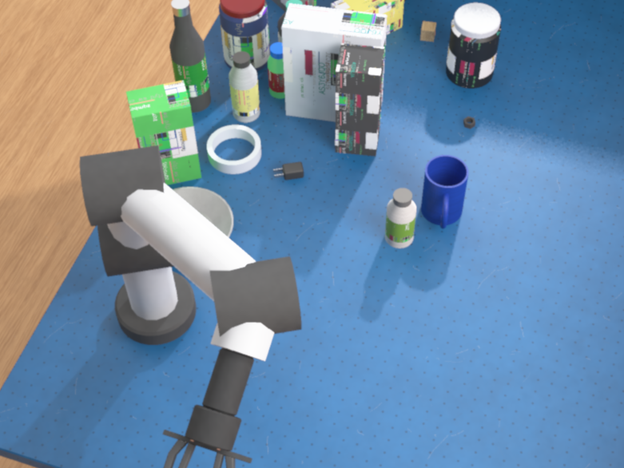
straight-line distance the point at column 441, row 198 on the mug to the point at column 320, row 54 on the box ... 0.32m.
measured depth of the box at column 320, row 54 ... 1.74m.
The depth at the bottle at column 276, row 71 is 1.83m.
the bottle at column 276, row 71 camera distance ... 1.83m.
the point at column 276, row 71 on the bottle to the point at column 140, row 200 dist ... 0.6m.
